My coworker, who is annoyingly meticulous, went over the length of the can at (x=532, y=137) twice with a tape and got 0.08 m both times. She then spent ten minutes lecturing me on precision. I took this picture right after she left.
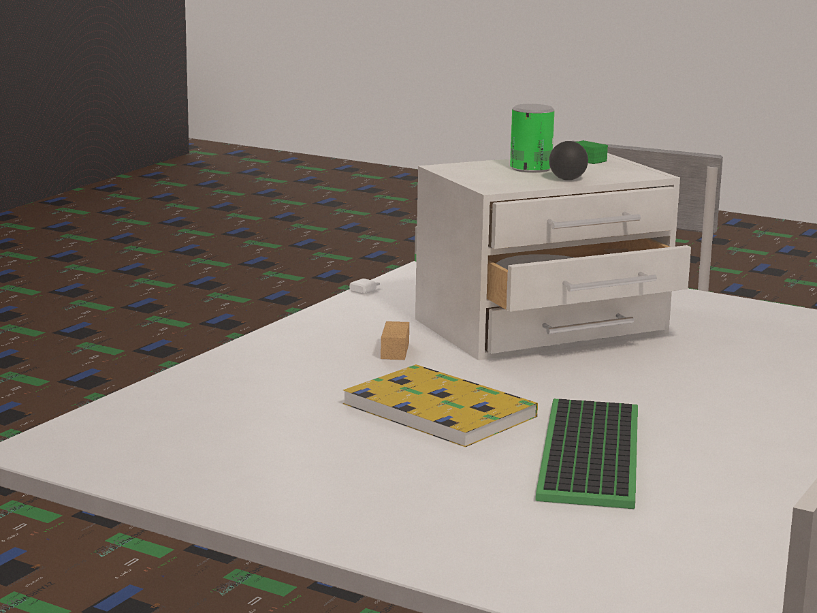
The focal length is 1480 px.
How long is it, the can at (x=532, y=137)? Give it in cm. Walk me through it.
Real size ~ 8.0 cm, as given
So the length is 8.0 cm.
